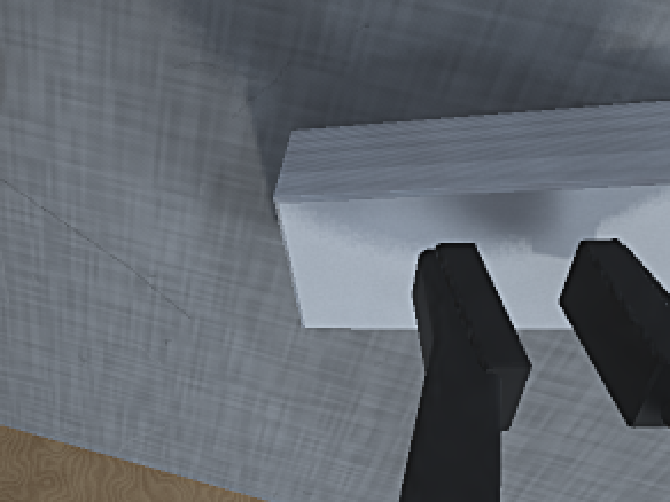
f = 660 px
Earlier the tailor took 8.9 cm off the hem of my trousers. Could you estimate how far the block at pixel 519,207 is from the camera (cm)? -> 13.1 cm
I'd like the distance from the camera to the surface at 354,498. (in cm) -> 25.6 cm
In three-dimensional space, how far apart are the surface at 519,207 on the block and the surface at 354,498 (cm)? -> 16 cm
